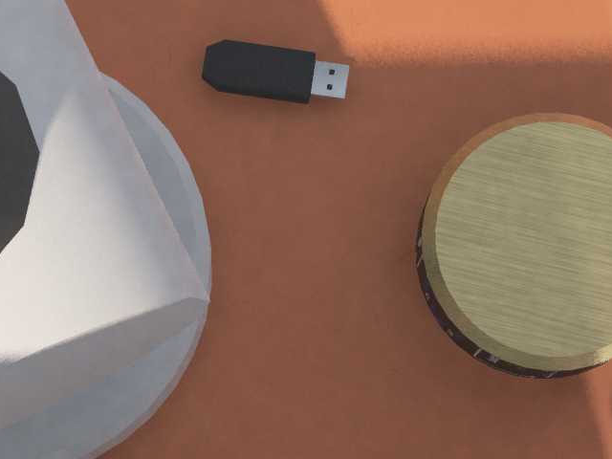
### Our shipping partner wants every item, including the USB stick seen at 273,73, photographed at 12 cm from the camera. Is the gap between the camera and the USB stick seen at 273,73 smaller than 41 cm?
no

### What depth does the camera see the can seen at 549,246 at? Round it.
62 cm

